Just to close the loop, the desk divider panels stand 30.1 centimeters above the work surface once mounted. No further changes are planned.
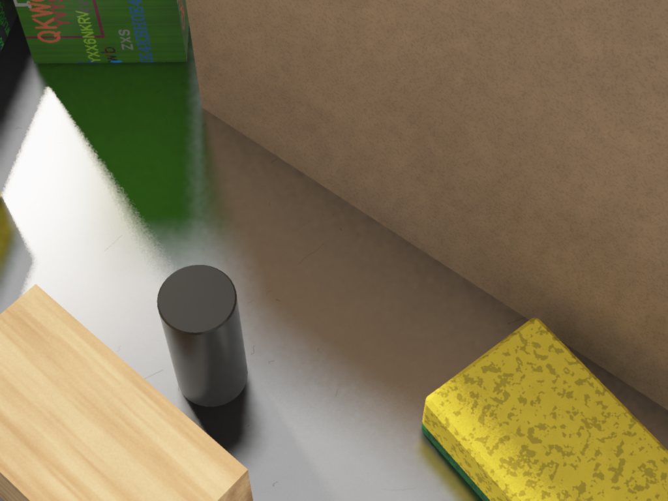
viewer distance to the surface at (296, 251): 53.7 centimeters
